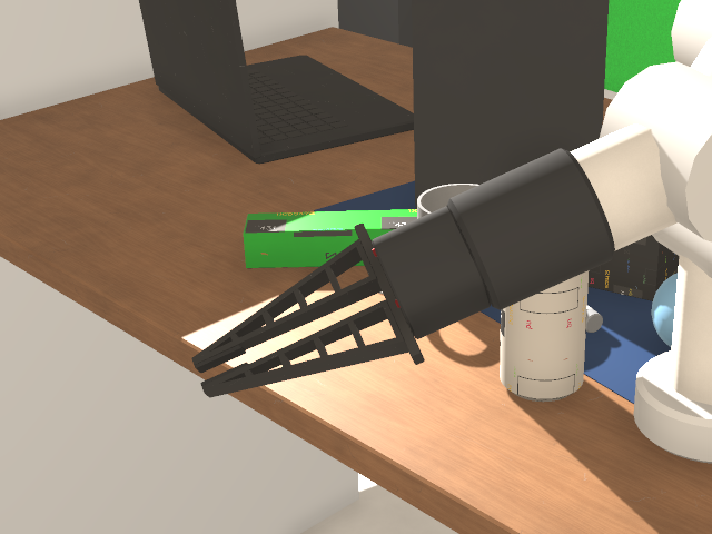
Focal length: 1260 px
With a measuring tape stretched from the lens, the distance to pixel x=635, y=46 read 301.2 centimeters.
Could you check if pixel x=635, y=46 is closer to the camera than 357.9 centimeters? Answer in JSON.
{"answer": true}
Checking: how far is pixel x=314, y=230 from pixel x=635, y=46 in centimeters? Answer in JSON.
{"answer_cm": 234.6}
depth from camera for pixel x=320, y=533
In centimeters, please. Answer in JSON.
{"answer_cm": 159.9}
